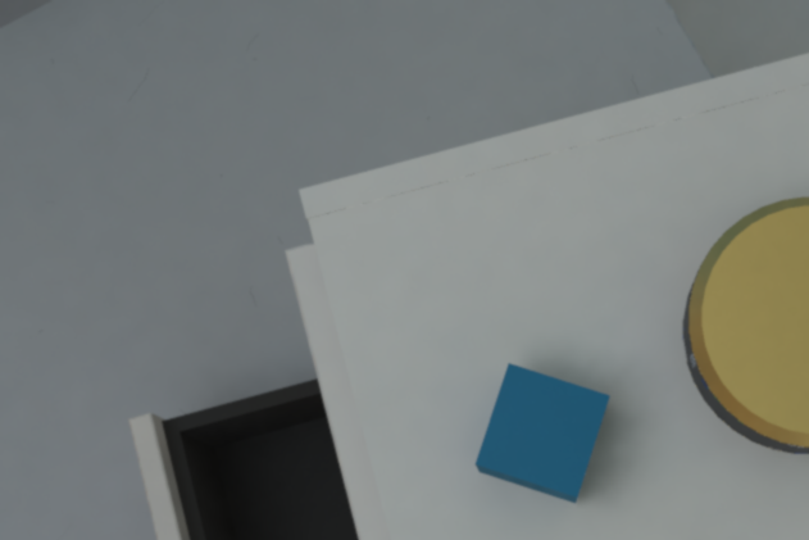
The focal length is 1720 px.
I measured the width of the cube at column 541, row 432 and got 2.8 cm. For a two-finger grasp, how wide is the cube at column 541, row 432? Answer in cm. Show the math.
Actual size = 2.8 cm (given)
So the width is 2.8 cm.
